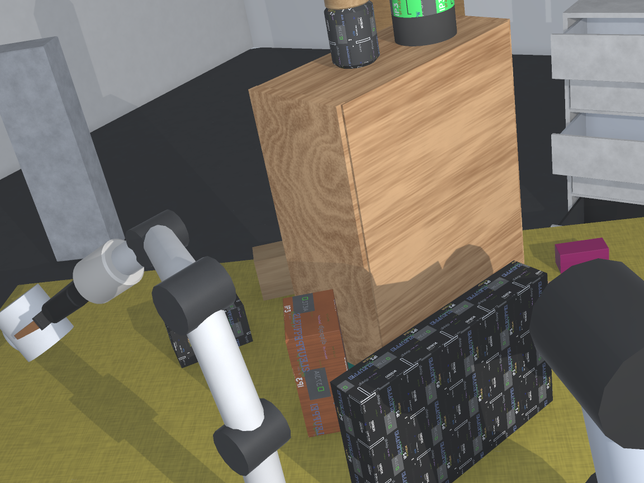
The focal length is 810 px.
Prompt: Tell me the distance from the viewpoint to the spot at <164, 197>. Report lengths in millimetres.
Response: 3646 millimeters

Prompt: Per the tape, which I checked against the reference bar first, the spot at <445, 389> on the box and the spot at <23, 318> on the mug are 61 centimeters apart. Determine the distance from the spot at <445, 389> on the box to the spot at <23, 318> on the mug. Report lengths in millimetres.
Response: 610 millimeters

